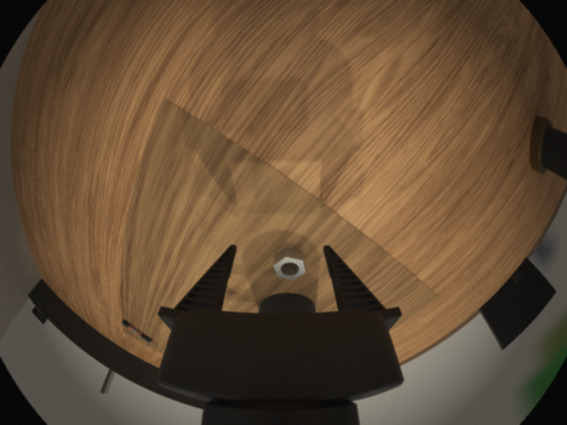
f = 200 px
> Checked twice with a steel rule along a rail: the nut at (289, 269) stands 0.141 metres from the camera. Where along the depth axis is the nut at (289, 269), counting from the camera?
0.141 metres
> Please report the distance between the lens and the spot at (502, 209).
0.121 metres
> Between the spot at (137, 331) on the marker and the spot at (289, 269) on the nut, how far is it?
0.313 metres
